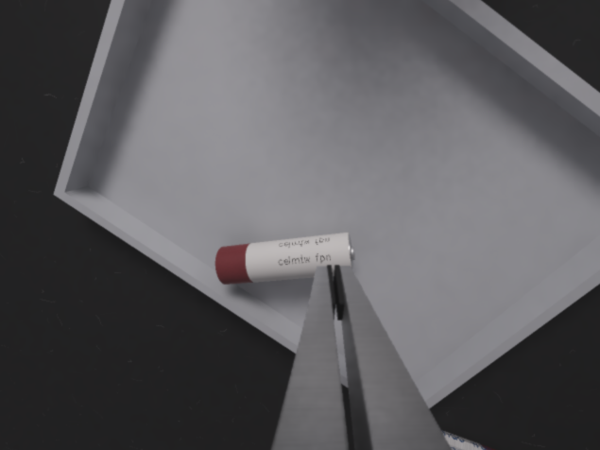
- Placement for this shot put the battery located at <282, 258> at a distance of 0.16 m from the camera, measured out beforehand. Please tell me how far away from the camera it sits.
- It's 0.16 m away.
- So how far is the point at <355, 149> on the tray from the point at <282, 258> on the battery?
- 0.068 m
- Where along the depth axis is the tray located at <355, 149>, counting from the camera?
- It's 0.155 m away.
